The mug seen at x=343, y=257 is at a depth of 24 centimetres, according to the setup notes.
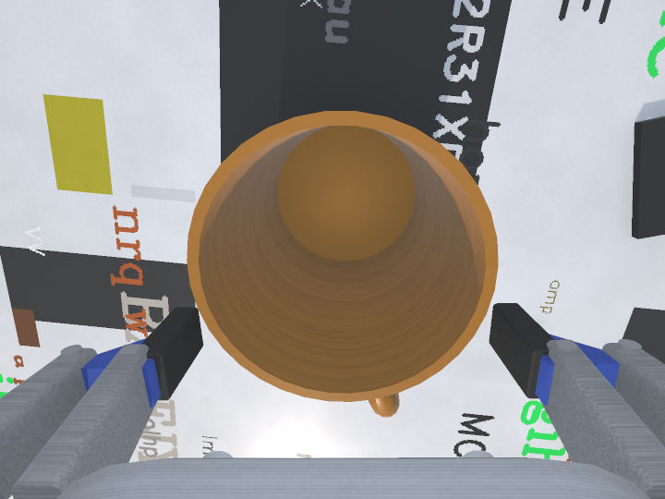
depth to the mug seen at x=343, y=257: 24 centimetres
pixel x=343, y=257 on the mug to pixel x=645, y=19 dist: 20 centimetres
